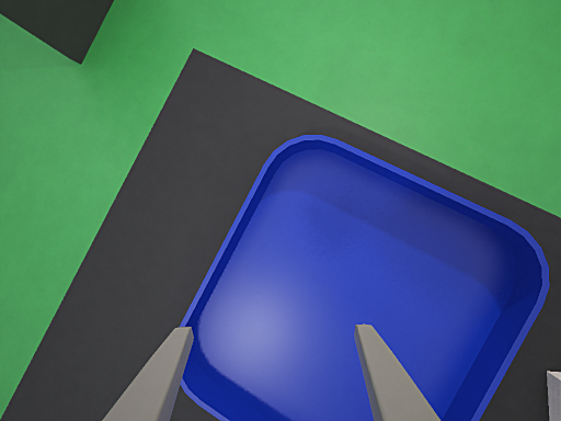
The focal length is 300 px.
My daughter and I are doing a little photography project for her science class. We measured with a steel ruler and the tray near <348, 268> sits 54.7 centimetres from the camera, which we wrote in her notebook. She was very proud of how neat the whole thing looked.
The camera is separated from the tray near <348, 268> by 54.7 centimetres.
